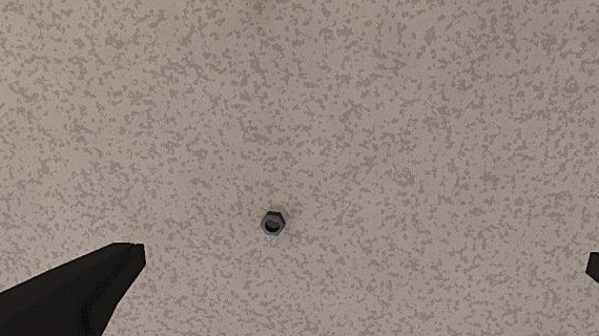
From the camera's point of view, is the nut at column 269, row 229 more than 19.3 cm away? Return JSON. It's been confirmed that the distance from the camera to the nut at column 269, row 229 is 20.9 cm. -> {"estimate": true}
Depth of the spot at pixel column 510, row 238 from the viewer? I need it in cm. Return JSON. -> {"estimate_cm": 20.5}
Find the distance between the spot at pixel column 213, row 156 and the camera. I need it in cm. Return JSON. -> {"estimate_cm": 20.4}
